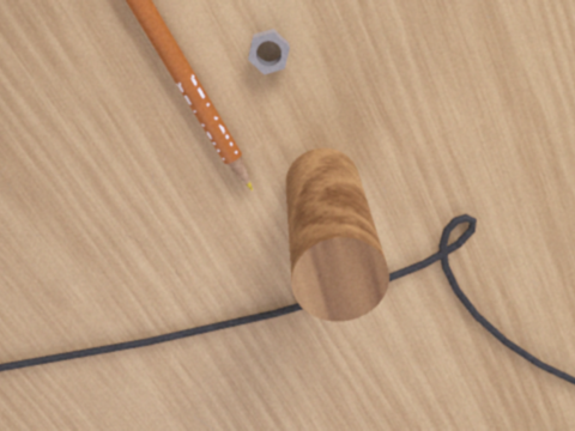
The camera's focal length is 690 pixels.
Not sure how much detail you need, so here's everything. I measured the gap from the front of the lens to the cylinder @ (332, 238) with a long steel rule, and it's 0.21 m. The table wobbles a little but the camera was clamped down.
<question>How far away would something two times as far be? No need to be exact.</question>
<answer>0.42 m</answer>
